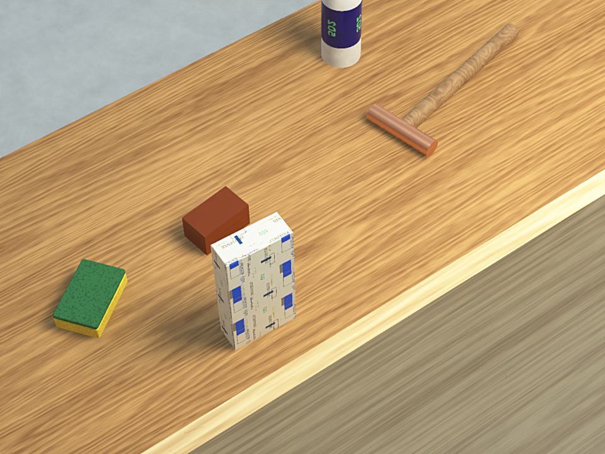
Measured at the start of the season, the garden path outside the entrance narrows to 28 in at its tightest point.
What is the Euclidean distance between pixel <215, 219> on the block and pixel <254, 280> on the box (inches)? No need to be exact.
8 in.
